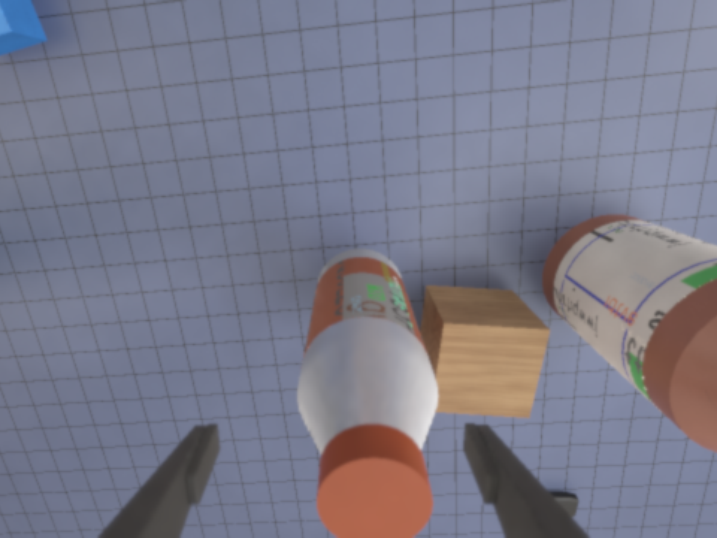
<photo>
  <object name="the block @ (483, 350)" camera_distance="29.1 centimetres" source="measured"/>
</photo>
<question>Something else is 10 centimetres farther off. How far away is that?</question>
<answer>39.1 centimetres</answer>
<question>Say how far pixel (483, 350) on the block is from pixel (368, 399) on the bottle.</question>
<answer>13.7 centimetres</answer>
